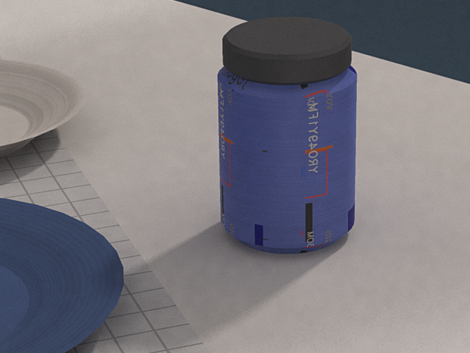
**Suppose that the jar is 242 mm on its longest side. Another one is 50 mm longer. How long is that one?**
292 mm.

